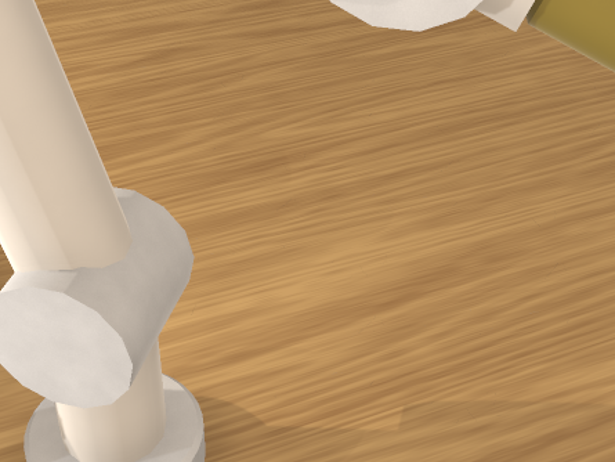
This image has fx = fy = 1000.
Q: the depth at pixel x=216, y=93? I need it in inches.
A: 44.8 inches
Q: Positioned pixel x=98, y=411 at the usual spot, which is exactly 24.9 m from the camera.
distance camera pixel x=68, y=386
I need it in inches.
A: 23.6 inches
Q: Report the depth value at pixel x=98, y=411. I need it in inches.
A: Roughly 24.9 inches. The 24.9 m figure must have the wrong number or unit.
